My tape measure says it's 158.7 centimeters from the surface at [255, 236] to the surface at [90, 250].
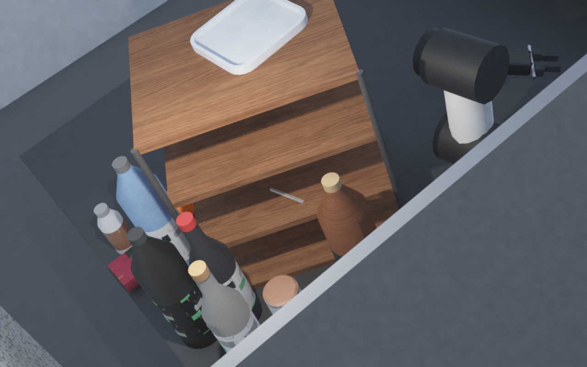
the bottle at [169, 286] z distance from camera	143.8 centimeters
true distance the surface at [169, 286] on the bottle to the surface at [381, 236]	61.6 centimeters
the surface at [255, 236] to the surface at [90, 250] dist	158.7 centimeters
